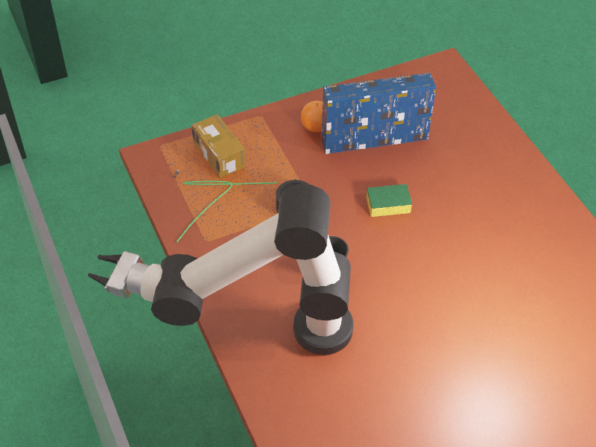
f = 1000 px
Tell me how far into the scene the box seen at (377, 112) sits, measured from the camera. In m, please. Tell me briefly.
I'd estimate 2.46 m.
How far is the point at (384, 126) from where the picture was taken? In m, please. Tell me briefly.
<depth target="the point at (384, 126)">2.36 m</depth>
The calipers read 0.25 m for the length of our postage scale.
2.36 m.
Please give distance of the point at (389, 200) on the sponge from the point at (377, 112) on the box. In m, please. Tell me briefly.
0.22 m
